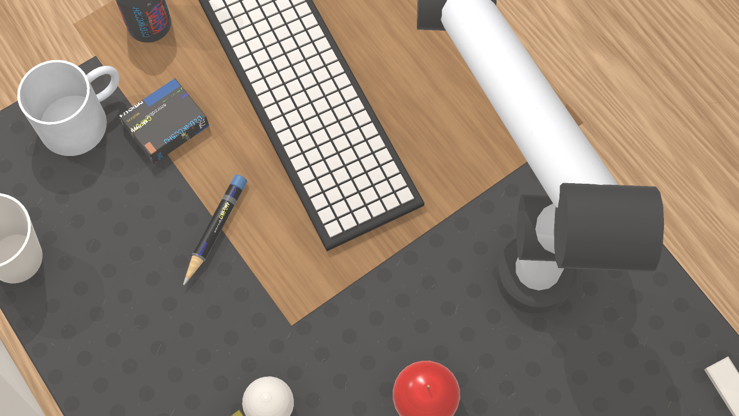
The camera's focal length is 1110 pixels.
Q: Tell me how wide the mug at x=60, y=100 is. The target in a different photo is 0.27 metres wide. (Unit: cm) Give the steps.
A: Depth ≈ 132.9 cm
Endpoints: (18, 102), (104, 113)
Apparent size = √((104 - 18)² + (113 - 102)²) = 87 px
Physical size = depth × apparent size / focal length = 132.9 × 87 / 1110 = 10.4 cm
